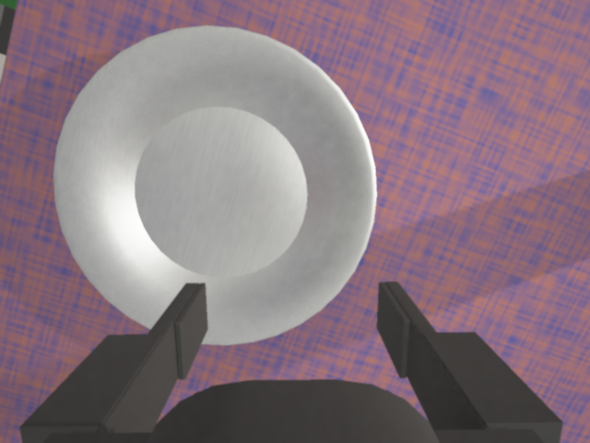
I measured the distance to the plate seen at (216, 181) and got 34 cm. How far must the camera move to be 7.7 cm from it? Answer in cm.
26.3 cm

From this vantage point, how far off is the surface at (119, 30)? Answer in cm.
31.7 cm

